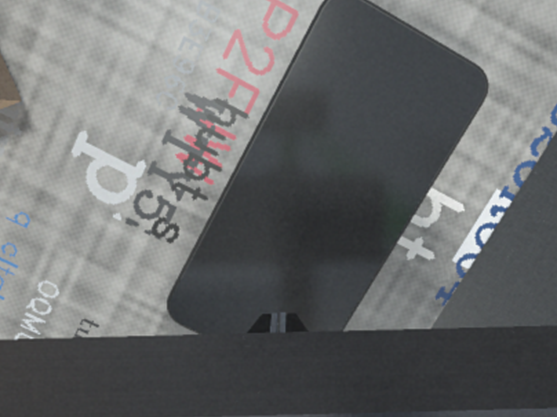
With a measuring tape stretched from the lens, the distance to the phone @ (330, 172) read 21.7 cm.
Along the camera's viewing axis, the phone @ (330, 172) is 21.7 cm out.
